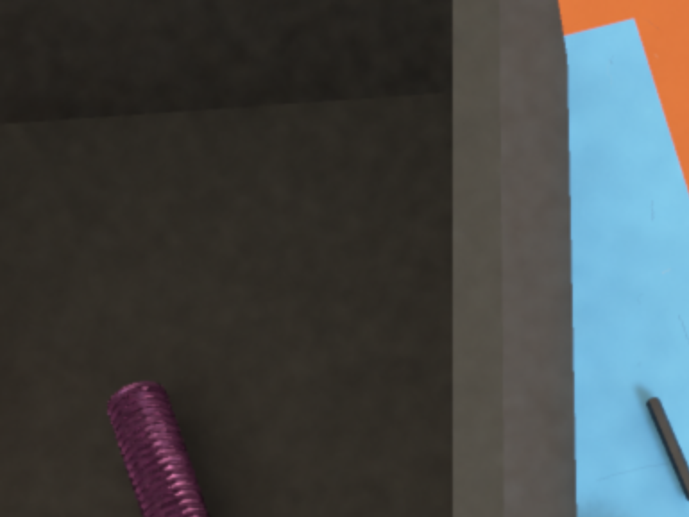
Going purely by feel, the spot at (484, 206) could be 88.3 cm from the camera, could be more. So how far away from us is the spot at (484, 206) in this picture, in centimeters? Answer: 101.9
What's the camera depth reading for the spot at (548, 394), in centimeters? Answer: 113.6
